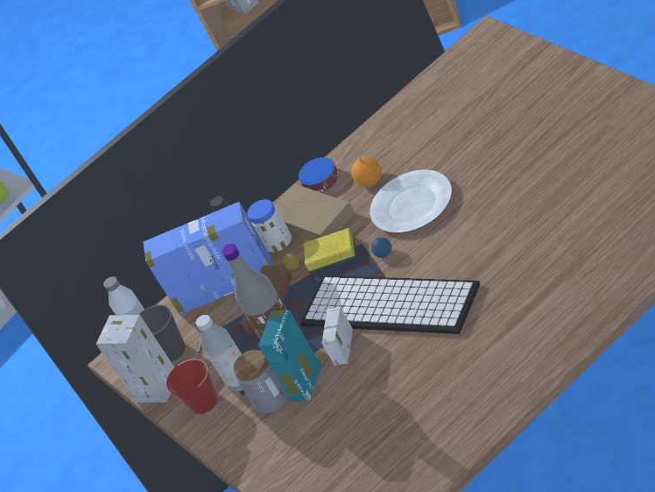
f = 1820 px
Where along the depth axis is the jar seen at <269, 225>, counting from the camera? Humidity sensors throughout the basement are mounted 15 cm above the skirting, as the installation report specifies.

384 cm

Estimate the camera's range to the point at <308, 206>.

391 cm

